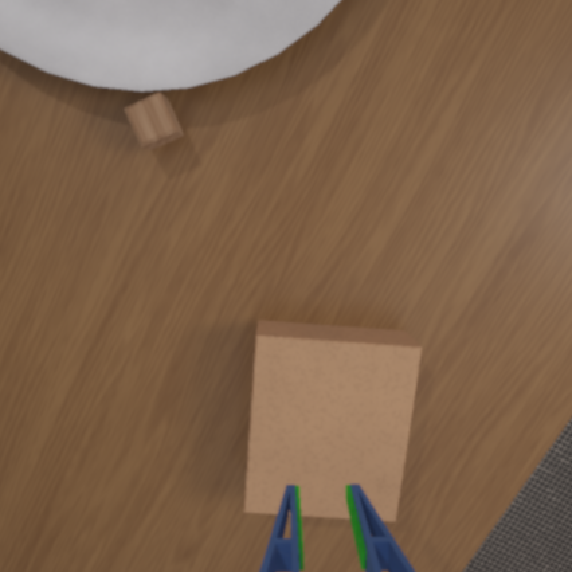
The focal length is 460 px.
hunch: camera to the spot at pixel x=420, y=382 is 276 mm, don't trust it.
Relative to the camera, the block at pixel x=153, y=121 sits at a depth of 213 mm.
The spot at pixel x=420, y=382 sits 259 mm from the camera.
